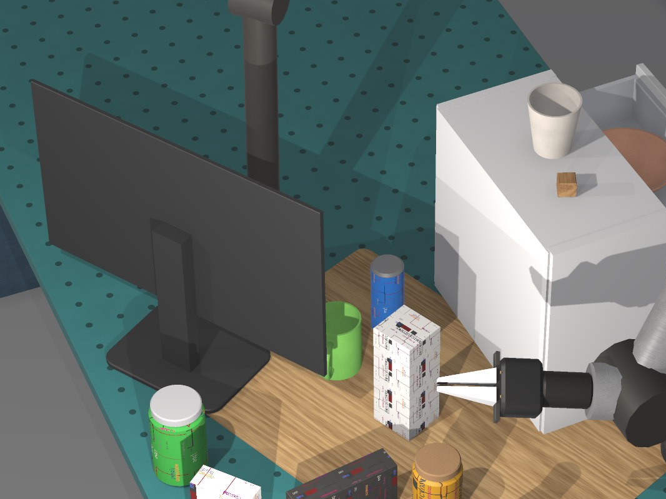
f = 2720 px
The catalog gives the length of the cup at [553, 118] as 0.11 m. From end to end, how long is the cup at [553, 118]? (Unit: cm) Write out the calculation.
Actual size ≈ 11.0 cm (given)
So the length is 11.0 cm.
